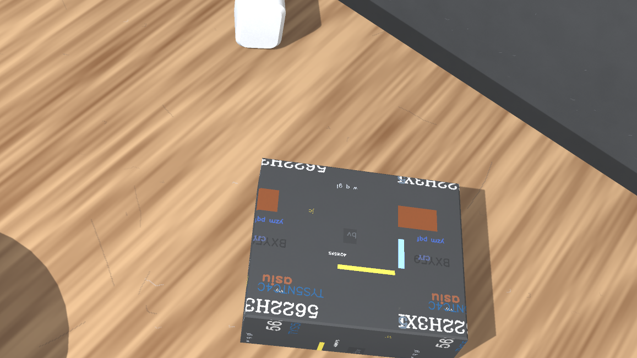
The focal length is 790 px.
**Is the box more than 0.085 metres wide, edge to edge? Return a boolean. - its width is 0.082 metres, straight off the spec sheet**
False

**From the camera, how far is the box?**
Approximately 0.298 metres.

